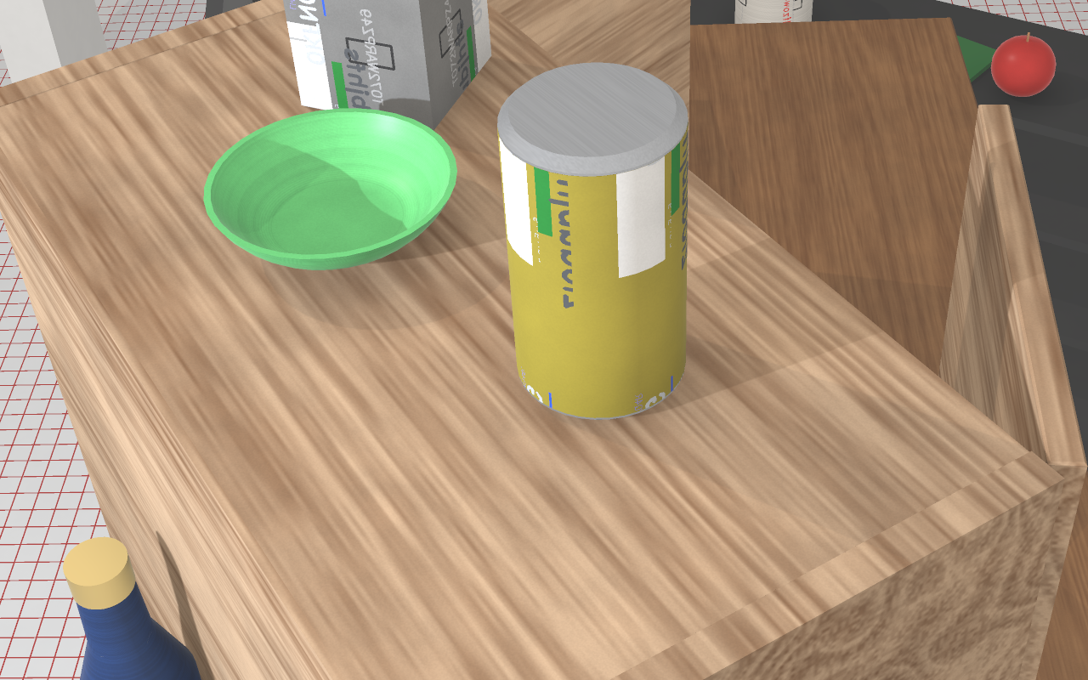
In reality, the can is 6.4 cm wide.
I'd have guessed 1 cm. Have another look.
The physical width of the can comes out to 6.4 cm.
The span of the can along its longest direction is 13.2 cm.
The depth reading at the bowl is 74.1 cm.
